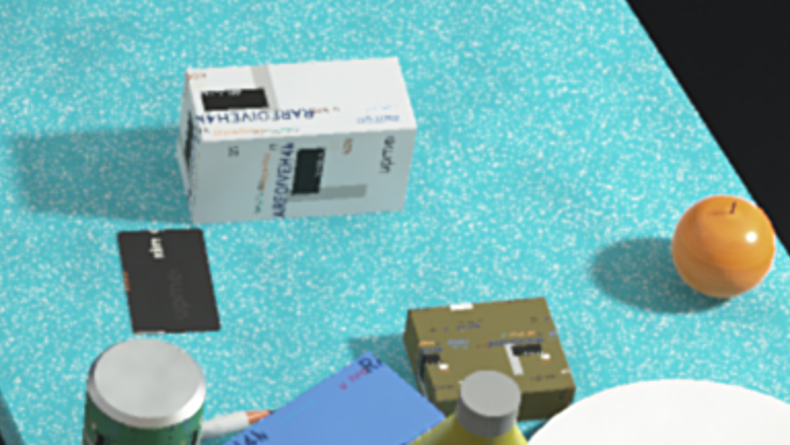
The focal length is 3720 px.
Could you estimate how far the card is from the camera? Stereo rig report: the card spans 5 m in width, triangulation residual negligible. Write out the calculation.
5 m can't be right, so I'll go by the picture.
Real span ~ 5.4 cm
Opposite edges: (125, 288), (210, 274)
Span in the image = sqrt((210 - 125)**2 + (288 - 274)**2) = 86 px
Depth = focal length * real span / span in the image = 3720 * 5.4 / 86 = 233.6 cm
